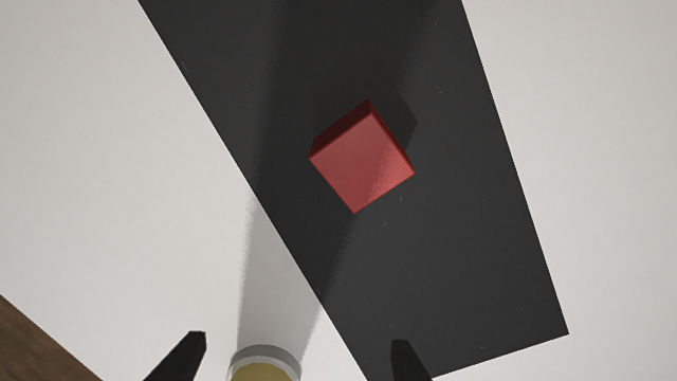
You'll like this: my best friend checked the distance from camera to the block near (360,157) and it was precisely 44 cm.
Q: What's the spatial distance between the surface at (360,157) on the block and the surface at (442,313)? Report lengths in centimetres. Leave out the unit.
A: 33.3
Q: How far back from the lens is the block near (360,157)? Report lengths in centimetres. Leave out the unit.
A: 44
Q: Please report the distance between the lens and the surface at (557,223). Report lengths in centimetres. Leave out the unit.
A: 56.7
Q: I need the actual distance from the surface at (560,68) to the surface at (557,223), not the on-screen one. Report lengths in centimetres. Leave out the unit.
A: 21.8
